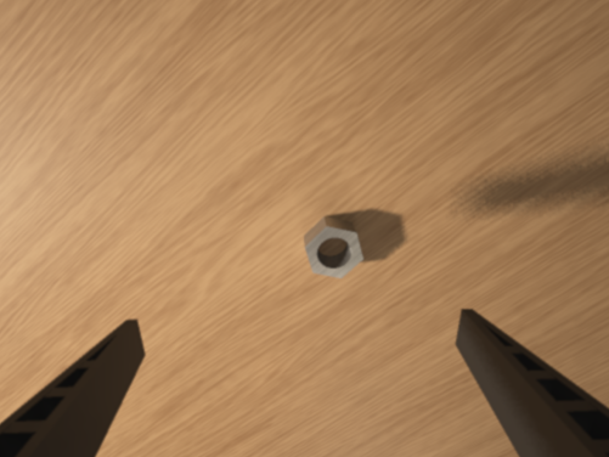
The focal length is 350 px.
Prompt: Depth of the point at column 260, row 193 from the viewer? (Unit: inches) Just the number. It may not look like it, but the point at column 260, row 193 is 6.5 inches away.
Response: 6.5

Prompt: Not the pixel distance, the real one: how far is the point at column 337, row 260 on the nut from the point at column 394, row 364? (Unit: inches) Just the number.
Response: 3.3

